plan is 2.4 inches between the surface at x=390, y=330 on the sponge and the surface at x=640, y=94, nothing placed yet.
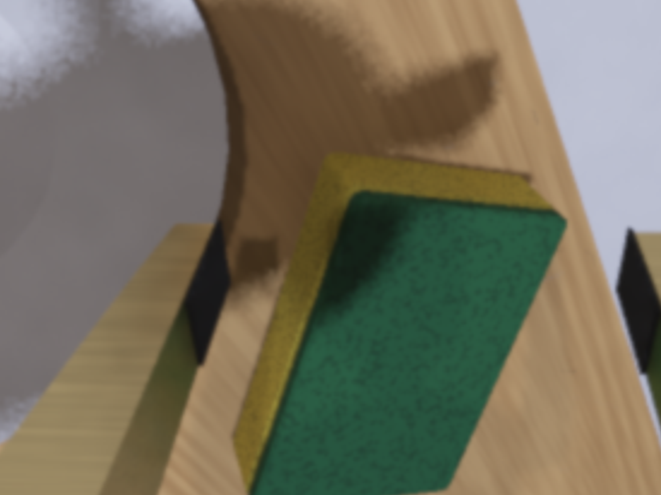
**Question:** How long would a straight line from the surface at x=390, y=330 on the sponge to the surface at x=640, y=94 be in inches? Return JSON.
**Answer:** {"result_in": 4.5}

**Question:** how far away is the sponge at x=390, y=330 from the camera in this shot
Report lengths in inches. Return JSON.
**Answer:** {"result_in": 8.6}

